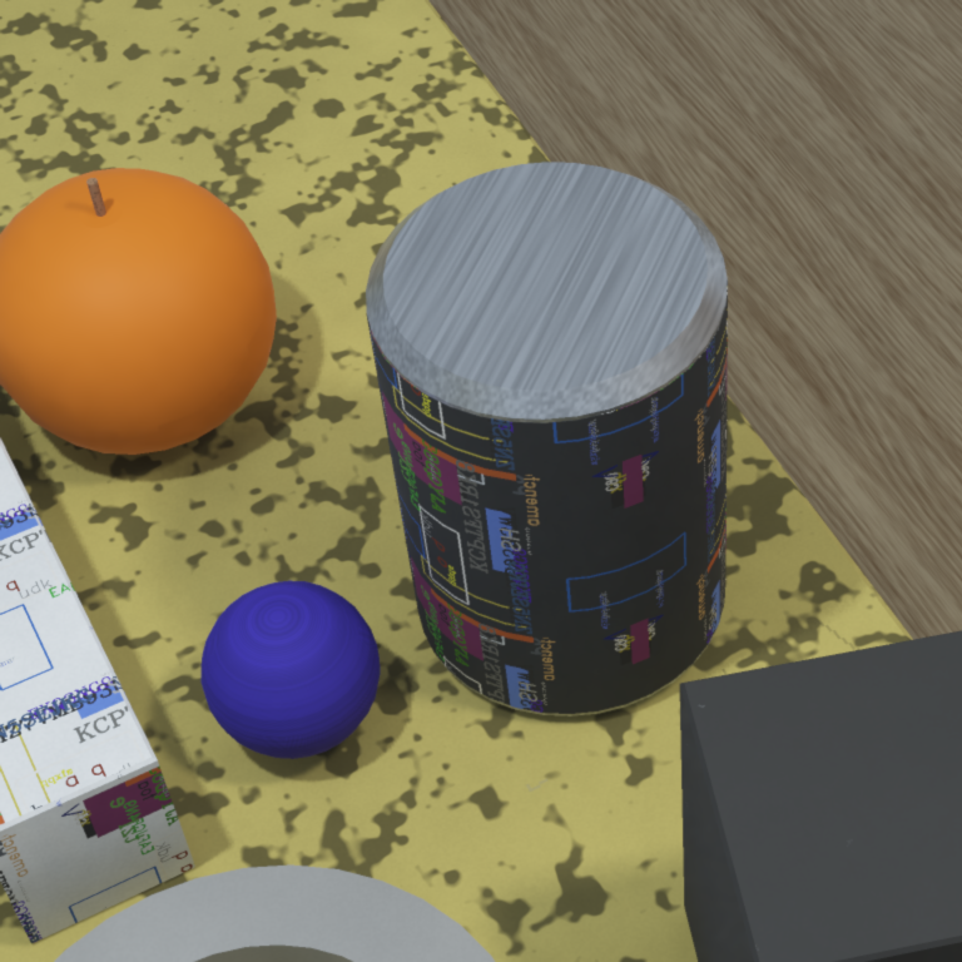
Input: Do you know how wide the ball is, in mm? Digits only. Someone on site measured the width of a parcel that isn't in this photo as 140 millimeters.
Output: 39
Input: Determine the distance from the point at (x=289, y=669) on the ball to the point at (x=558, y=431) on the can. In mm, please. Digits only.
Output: 91
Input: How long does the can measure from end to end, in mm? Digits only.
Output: 126
